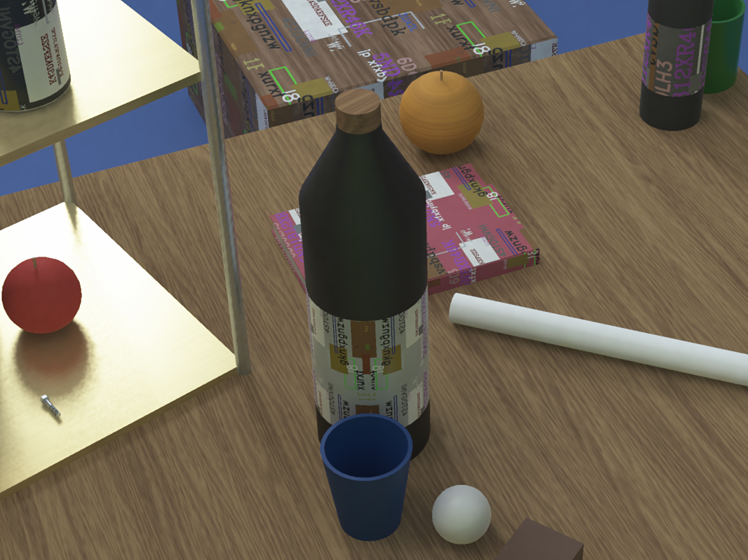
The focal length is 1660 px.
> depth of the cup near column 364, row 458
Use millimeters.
1223
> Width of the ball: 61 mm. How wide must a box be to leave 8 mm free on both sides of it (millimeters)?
77
